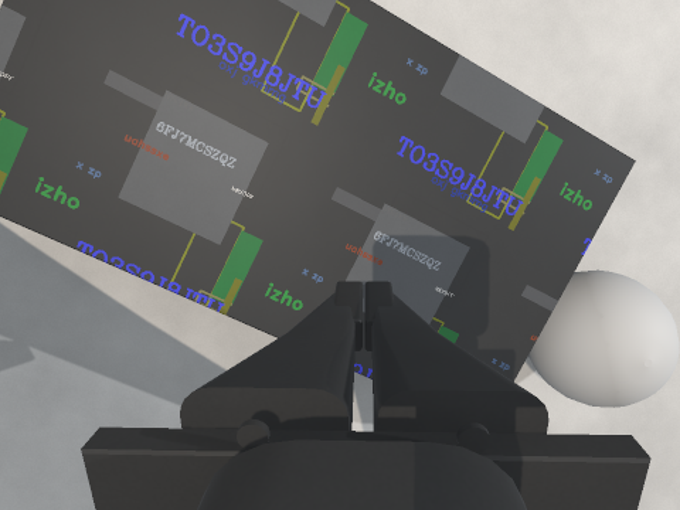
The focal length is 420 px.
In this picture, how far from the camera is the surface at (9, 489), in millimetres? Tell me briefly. The surface at (9, 489) sits about 230 mm away.
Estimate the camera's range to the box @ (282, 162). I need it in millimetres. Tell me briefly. Approximately 167 mm.
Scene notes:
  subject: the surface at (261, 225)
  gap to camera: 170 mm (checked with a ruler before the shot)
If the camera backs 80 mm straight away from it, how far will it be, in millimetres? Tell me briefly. That would be 250 mm.
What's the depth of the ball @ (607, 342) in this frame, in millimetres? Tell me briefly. The camera is 176 mm from the ball @ (607, 342).
